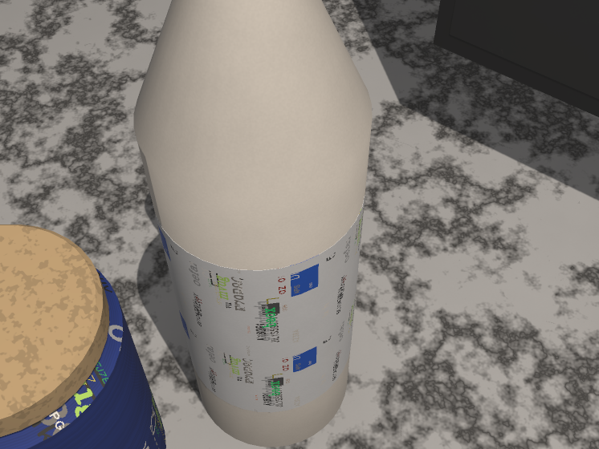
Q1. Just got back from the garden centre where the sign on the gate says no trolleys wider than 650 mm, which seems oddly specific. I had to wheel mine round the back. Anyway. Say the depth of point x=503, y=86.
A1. 524 mm.

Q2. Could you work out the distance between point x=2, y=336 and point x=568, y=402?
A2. 271 mm.

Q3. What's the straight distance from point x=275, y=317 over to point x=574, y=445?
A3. 185 mm.

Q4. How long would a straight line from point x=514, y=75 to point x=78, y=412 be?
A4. 283 mm.

